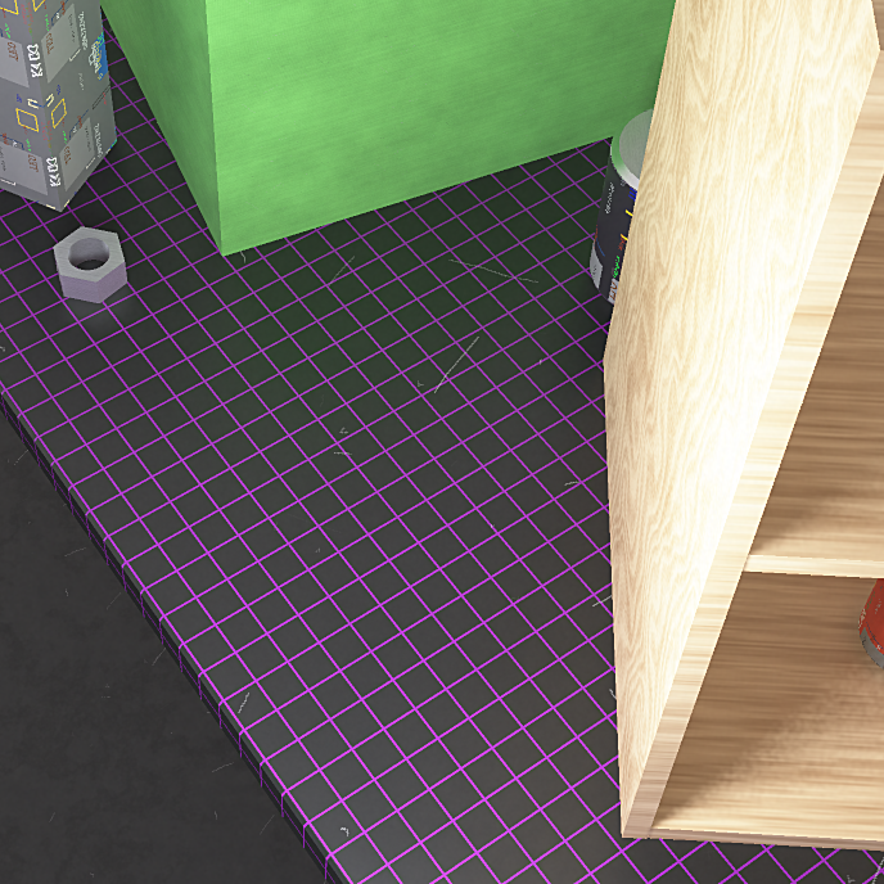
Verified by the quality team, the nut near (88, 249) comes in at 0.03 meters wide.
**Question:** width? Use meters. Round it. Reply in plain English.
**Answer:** It's 0.03 meters, as stated.

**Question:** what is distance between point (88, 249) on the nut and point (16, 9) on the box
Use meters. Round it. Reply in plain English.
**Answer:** Straight line: 0.13 meters.

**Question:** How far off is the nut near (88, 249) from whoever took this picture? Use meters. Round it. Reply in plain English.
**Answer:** The camera is 0.86 meters from the nut near (88, 249).

